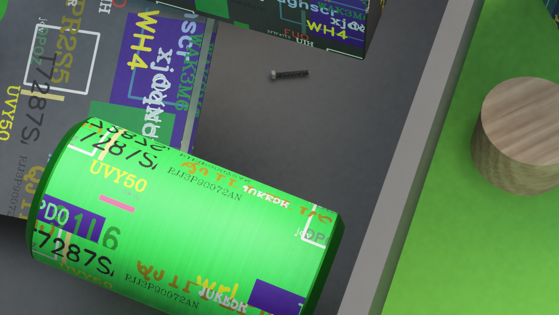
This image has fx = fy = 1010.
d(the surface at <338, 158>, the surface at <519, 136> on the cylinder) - 9.6 centimeters
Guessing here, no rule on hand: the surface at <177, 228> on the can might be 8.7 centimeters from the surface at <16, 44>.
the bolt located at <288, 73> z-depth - 57.2 centimeters
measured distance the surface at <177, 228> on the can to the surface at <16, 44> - 15.4 centimeters
